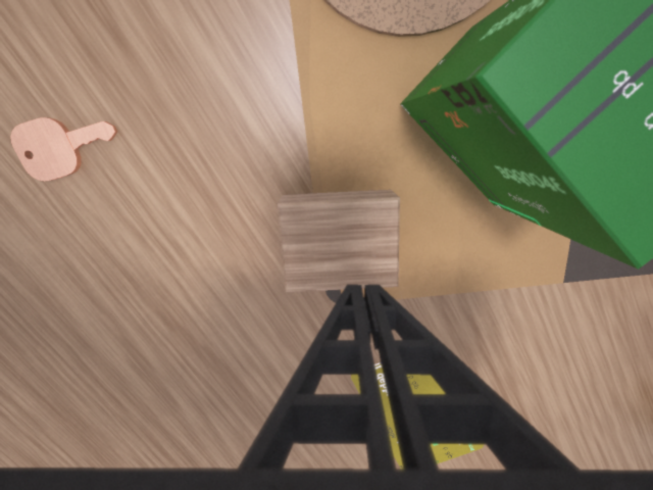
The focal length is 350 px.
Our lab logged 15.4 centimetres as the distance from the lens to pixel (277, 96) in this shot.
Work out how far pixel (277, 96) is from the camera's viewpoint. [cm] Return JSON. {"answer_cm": 15.4}
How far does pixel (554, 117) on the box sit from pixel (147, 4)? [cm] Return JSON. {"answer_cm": 15.8}
